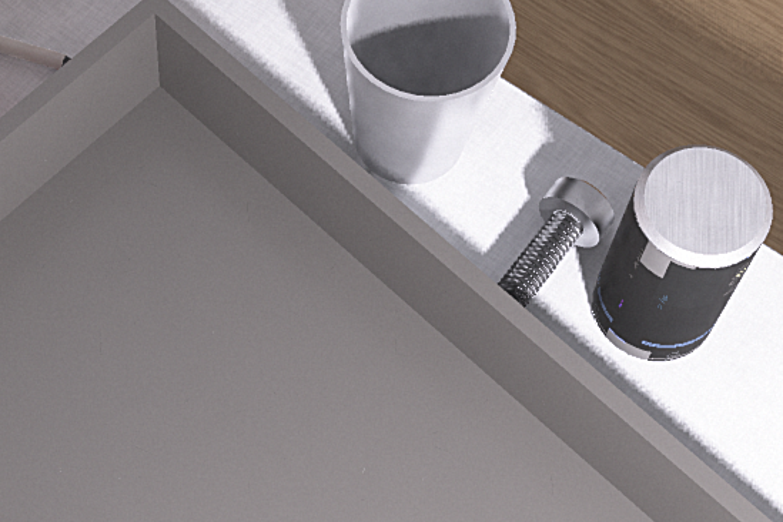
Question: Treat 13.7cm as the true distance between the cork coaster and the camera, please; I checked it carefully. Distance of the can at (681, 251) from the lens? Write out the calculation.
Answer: Physical span ≈ 6.3 cm
Endpoints: (621, 224), (738, 282)
Span in the image = √((738 − 621)² + (282 − 224)²) = 131 px
Focal length ≈ 1870 px
Depth = focal length × physical span / span in the image = 1870 × 6.3 / 131 = 89.9 cm
